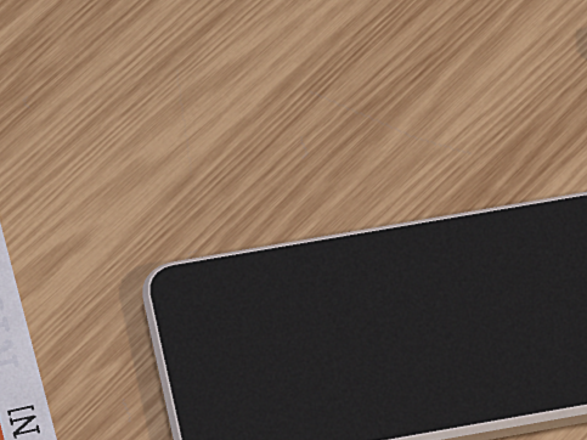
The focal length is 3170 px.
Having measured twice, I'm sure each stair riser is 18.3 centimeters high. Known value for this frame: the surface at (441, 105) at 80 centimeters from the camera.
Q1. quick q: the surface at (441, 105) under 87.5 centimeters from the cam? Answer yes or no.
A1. yes

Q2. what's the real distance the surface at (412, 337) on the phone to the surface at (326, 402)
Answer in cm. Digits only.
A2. 2.7

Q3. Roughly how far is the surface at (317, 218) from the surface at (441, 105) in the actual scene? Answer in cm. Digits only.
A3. 4.6

